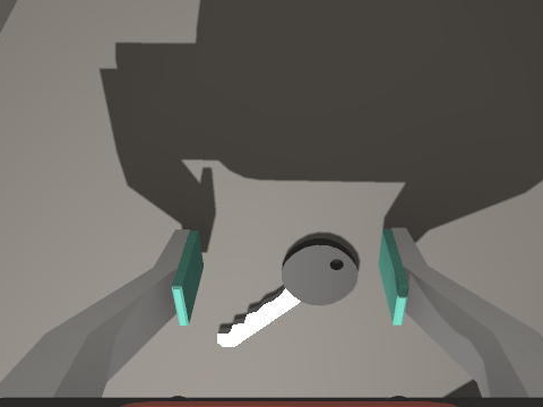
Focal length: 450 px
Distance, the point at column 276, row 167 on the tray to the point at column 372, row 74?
~34 millimeters.

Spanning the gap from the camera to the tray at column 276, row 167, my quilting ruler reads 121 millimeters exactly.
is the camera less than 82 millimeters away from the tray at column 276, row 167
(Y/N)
N.

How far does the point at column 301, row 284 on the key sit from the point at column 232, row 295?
~24 millimeters.

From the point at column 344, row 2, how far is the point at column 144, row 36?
~47 millimeters.

